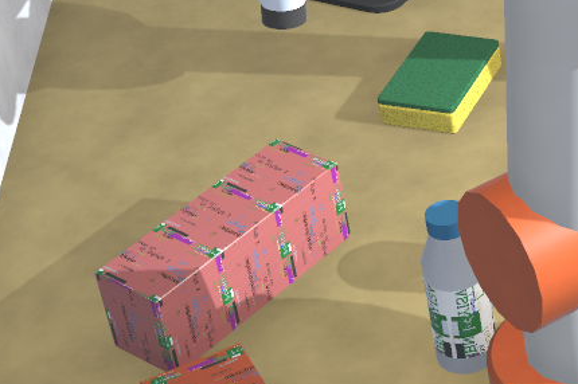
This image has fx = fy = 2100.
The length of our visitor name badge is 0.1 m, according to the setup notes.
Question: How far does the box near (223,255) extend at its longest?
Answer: 0.21 m.

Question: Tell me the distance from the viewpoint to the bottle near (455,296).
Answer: 1.5 m.

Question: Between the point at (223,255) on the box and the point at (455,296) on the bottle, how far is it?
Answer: 0.19 m.

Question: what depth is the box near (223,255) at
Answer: 1.57 m.

